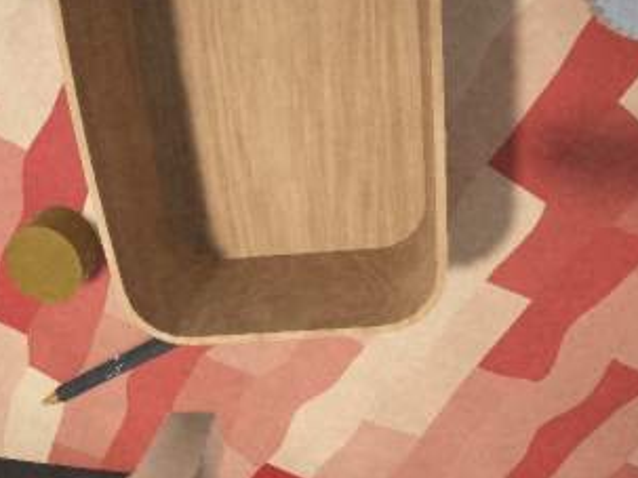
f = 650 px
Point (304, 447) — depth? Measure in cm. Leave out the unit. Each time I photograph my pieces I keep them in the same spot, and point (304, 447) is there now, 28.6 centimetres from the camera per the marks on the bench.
28.6

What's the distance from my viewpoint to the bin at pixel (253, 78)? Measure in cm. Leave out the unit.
21.6

